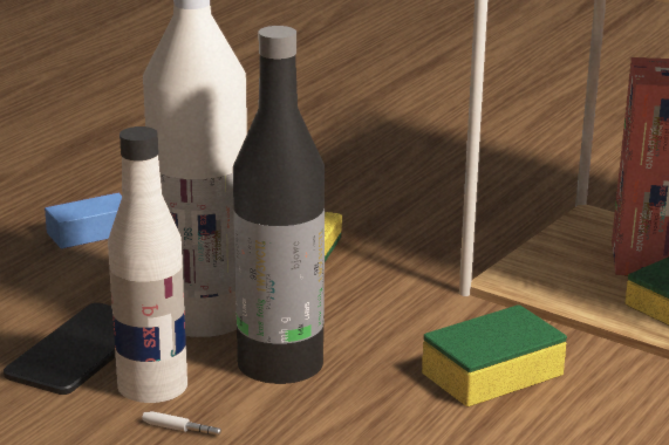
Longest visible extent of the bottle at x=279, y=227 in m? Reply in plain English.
Probably 0.31 meters.

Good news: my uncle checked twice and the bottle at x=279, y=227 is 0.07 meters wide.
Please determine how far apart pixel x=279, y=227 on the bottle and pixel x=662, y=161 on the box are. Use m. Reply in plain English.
I get 0.37 meters.

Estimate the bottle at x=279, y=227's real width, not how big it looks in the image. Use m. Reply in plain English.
You said it's 0.07 meters.

